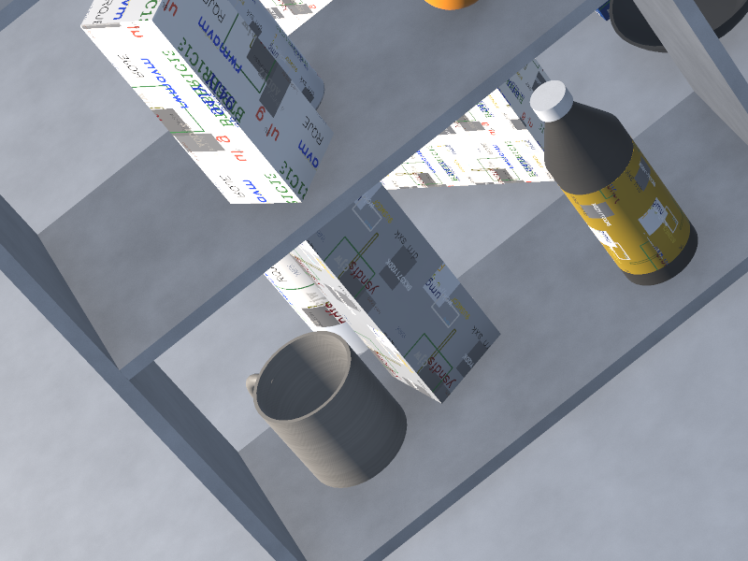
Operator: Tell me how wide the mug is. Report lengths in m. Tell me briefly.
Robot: Probably around 0.09 m.
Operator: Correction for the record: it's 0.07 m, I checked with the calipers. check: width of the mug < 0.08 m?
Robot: yes
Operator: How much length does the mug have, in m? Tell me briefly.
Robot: 0.1 m end to end.
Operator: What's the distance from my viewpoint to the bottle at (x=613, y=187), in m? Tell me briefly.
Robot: It's 1.93 m away.
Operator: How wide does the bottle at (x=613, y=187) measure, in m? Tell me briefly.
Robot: 0.05 m
